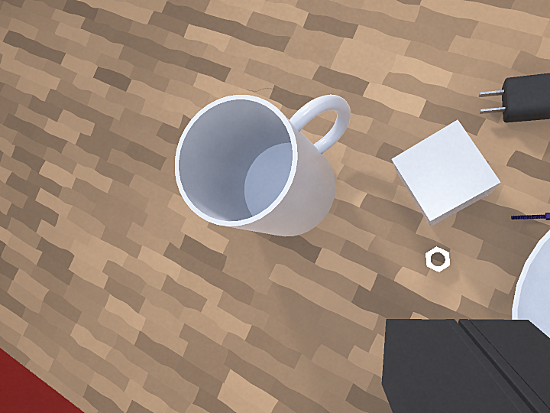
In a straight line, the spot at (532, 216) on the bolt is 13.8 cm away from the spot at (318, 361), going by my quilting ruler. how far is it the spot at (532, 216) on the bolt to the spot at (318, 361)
13.8 cm
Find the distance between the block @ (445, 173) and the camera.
About 21.7 cm
